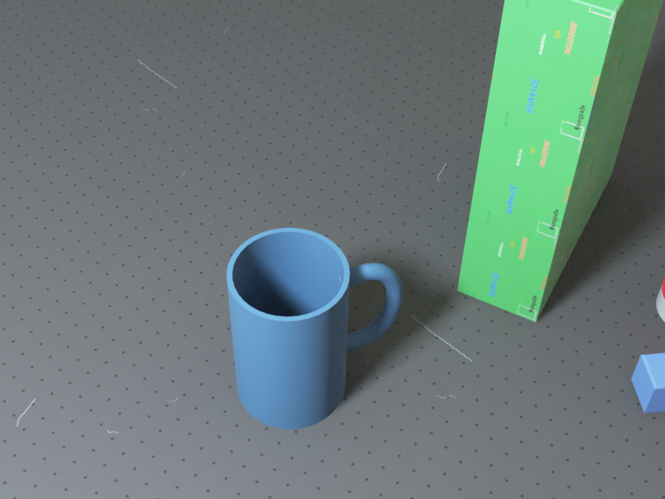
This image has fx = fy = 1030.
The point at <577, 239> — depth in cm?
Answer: 70.2
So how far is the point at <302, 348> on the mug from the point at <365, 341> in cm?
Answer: 7.6
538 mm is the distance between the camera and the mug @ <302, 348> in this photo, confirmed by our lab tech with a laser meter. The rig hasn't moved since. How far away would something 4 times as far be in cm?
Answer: 215.2
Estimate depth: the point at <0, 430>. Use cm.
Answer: 59
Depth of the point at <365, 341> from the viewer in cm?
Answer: 60.4
